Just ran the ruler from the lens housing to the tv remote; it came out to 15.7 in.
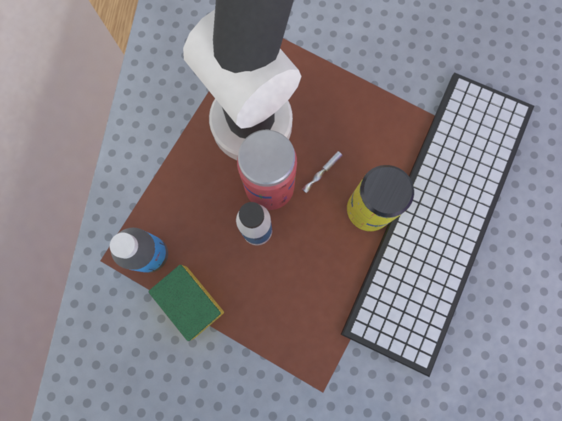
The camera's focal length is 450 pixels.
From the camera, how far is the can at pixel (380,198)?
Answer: ~21.3 in
